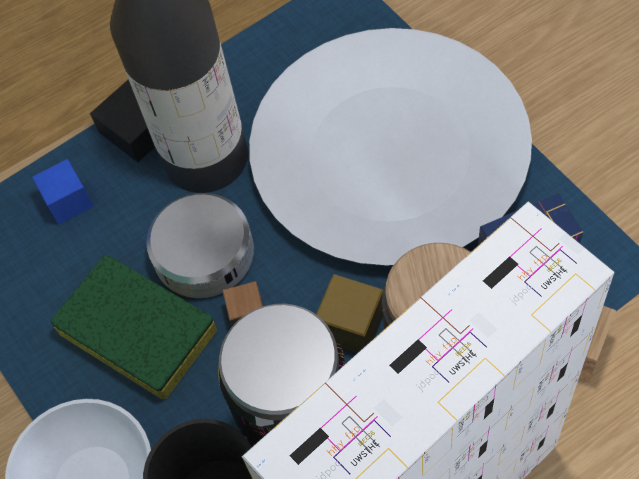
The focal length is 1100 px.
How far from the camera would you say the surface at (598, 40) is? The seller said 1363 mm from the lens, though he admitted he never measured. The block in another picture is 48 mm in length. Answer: Estimated at 1005 mm.
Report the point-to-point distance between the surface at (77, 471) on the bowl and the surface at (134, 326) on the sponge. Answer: About 120 mm.
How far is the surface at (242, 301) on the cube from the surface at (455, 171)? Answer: About 219 mm, straight-line.
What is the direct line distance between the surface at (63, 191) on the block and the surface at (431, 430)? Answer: Close to 499 mm.
